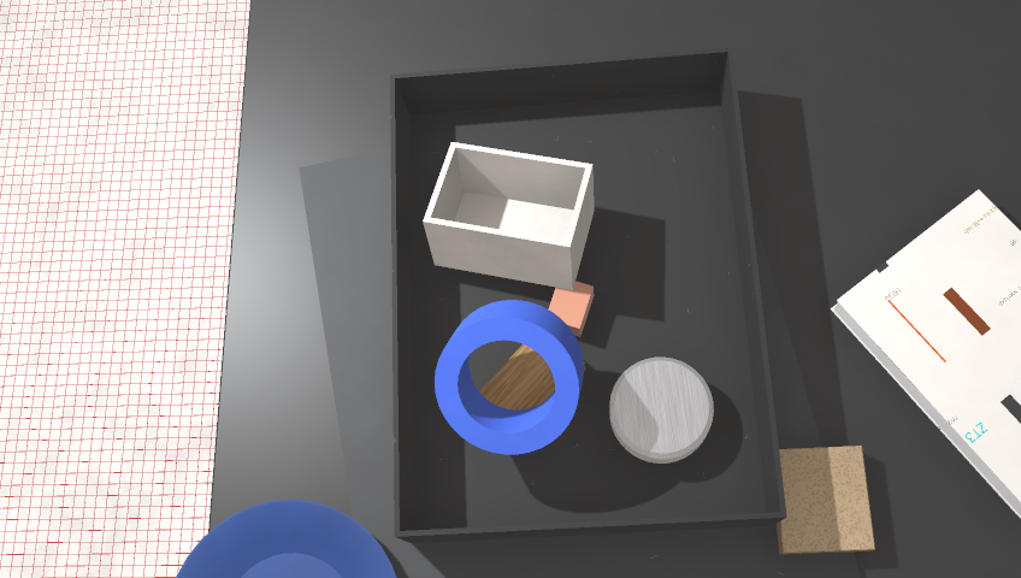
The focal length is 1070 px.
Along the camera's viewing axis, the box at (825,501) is 86.2 cm out.
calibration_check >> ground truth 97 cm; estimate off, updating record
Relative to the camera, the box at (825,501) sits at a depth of 97 cm.
